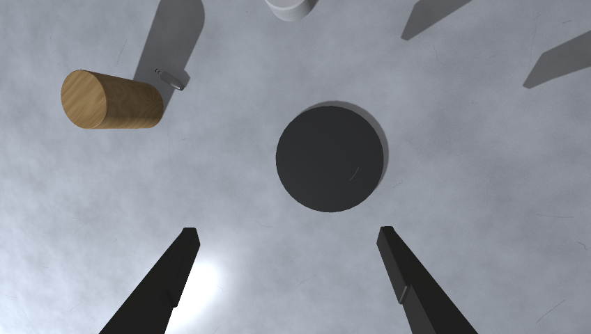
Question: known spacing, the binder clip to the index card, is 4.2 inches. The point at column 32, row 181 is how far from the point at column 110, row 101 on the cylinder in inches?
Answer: 9.1 inches or so.

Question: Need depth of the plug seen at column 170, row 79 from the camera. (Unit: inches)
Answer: I'd estimate 9.7 inches.

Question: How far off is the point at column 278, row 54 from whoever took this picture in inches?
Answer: 9 inches, roughly.

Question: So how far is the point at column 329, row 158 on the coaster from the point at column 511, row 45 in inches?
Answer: roughly 6.3 inches

